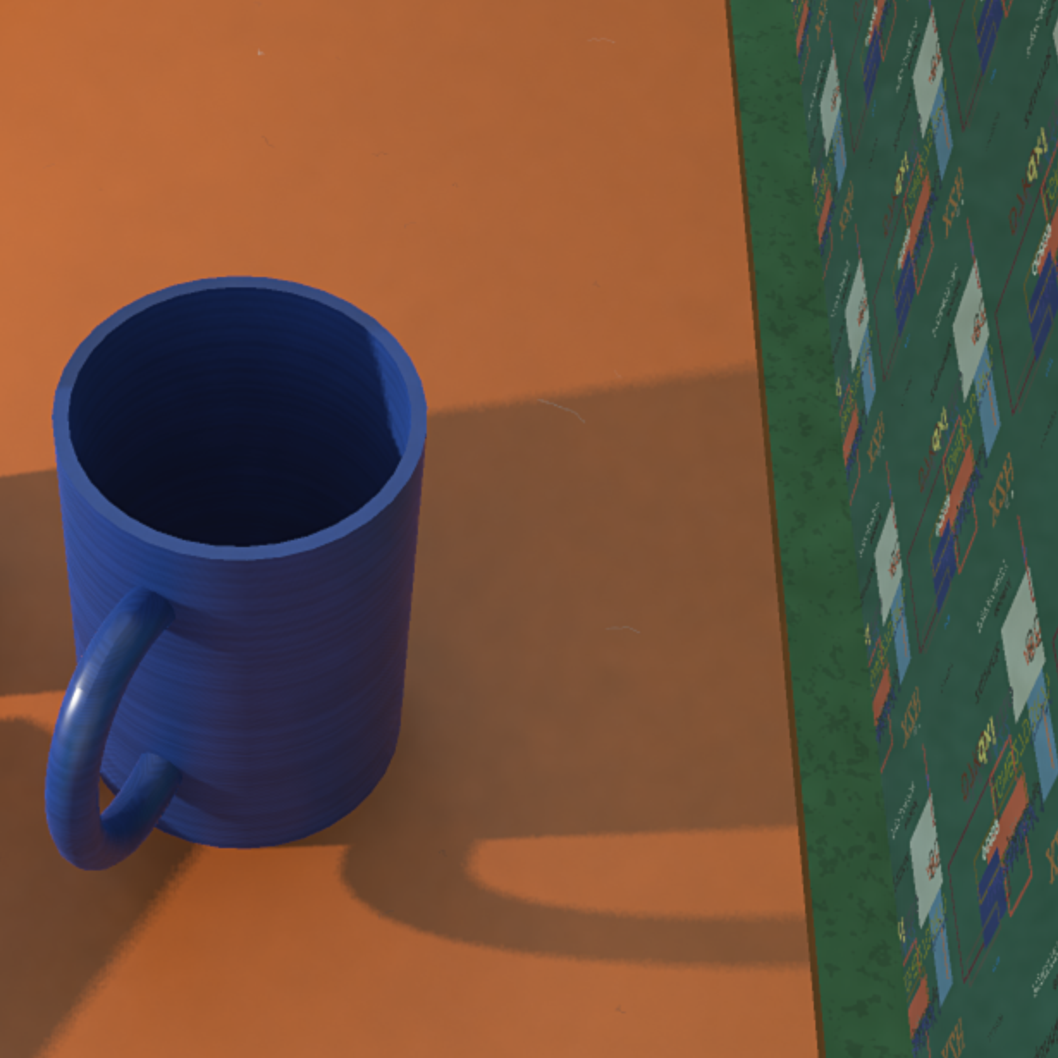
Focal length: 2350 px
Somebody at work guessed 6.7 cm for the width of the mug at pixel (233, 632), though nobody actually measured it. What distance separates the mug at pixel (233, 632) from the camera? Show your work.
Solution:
True span ≈ 6.7 cm
Edges: (68, 571), (414, 577)
Span in pixels = √((414 - 68)² + (577 - 571)²) = 346 px
Distance from the camera = focal length · true span / span in pixels = 2350 · 6.7 / 346 = 45.5 cm
